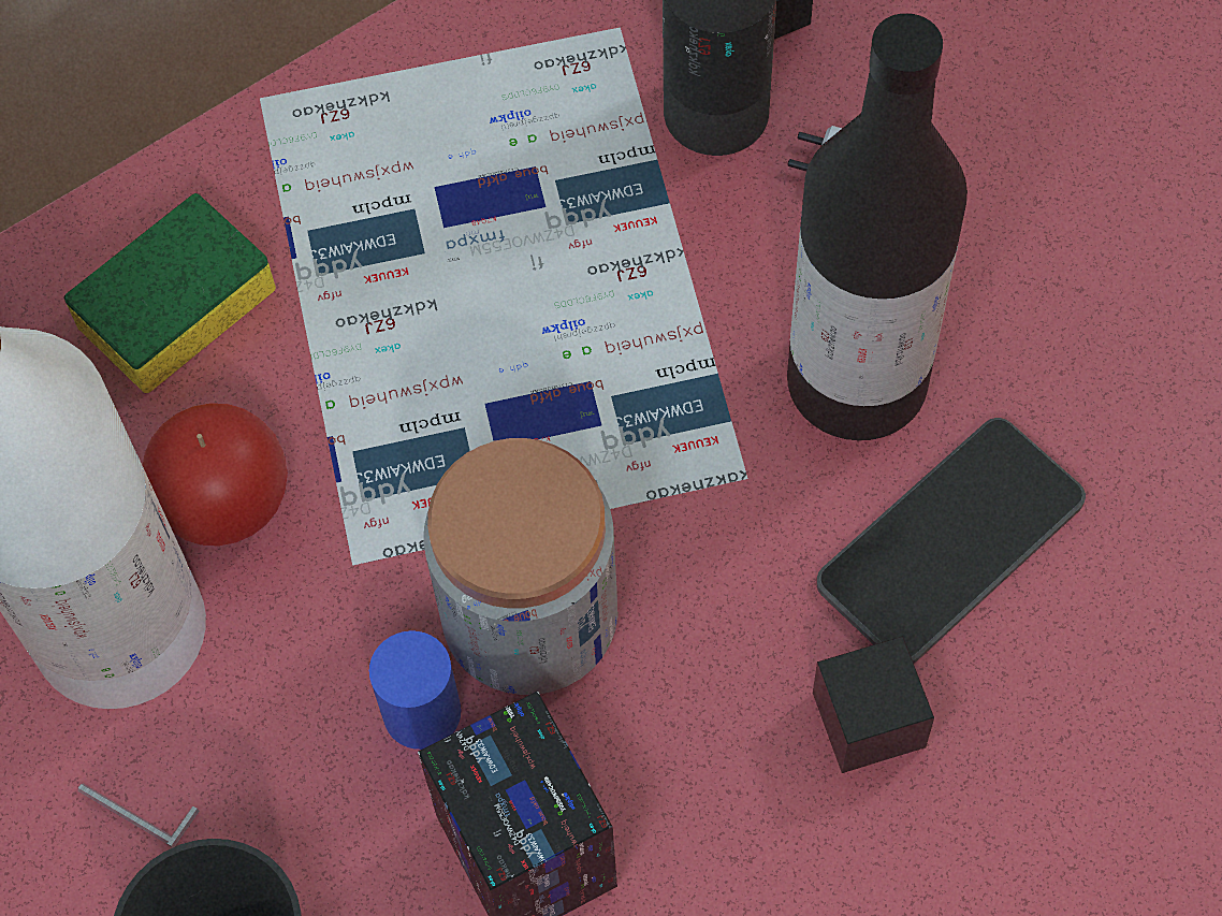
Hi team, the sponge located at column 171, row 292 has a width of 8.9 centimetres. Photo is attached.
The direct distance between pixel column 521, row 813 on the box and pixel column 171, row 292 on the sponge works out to 49 centimetres.
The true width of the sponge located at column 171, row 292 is 8.9 centimetres.
